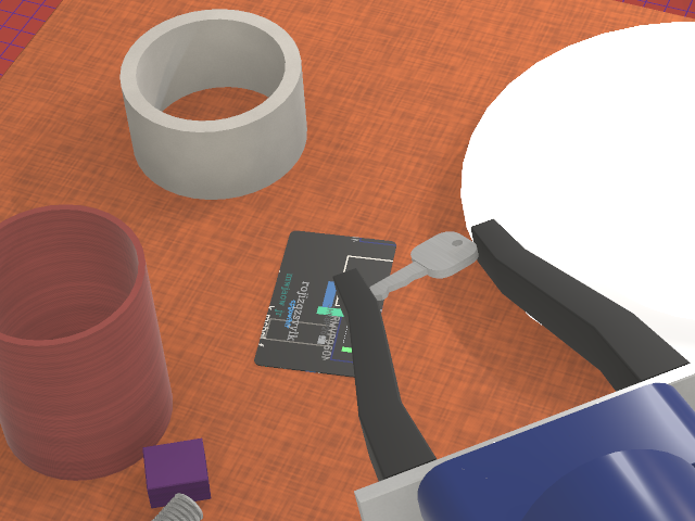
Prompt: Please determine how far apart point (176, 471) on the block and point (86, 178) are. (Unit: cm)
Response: About 20.6 cm

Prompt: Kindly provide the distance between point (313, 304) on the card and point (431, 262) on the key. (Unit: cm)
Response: About 22.3 cm

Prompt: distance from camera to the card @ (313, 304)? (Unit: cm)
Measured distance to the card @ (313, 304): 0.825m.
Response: 82.5 cm

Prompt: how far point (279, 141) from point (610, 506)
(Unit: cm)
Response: About 44.1 cm

